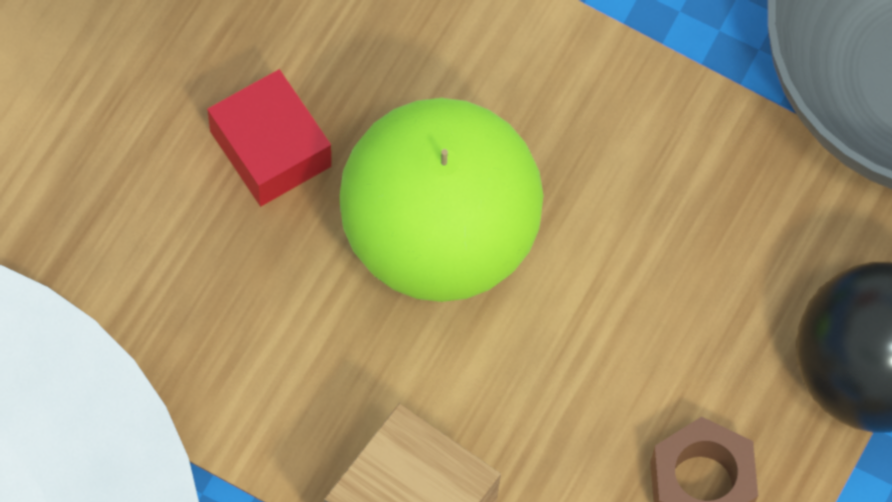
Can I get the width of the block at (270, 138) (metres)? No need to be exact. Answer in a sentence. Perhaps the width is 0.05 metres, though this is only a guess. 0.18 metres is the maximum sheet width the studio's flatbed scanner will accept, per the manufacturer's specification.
Edge to edge, the block at (270, 138) spans 0.04 metres.
